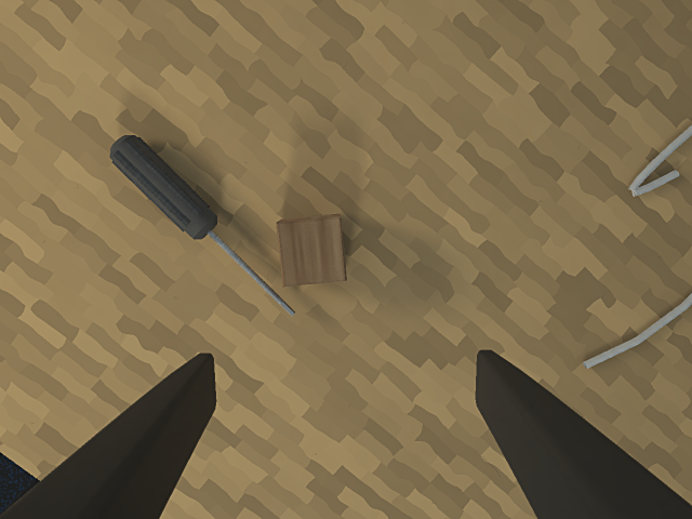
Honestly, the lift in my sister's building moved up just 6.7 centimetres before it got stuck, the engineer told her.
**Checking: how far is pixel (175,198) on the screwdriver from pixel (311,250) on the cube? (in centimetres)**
8

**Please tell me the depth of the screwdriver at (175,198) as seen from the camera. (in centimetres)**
29.1

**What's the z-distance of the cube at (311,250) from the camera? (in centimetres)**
28.1

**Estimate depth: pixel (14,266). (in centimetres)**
31.2

